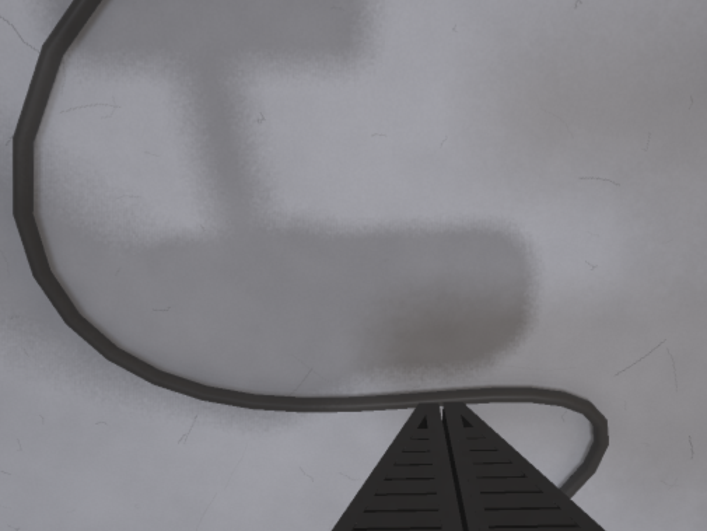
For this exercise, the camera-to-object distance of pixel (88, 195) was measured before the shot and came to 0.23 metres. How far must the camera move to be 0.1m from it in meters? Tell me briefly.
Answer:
That would be 0.13m.
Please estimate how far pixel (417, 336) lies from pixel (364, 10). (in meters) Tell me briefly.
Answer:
0.122m
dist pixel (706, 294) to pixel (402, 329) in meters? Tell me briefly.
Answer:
0.12m
